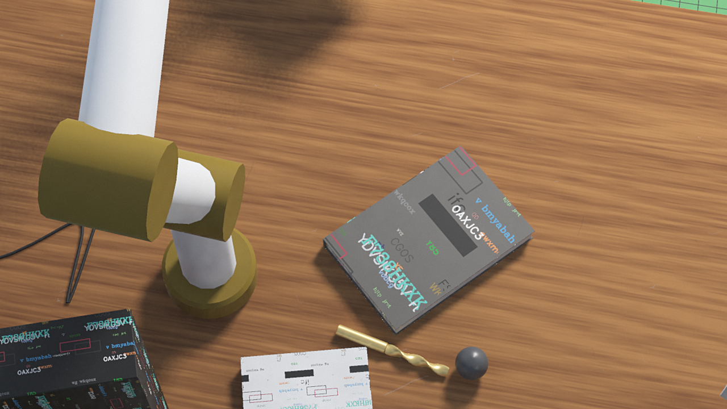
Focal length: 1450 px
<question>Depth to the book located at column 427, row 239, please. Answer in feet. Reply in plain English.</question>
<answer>Around 4.8 feet.</answer>
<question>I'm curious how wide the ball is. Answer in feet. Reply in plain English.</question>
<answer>It measures about 0.1 feet.</answer>
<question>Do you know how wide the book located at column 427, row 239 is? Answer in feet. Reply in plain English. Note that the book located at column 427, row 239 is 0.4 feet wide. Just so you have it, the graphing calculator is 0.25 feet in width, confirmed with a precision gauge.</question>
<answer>No need to estimate: it's 0.4 feet.</answer>
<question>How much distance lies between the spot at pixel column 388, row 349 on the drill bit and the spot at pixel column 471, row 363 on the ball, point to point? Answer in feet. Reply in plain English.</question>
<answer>0.3 feet</answer>
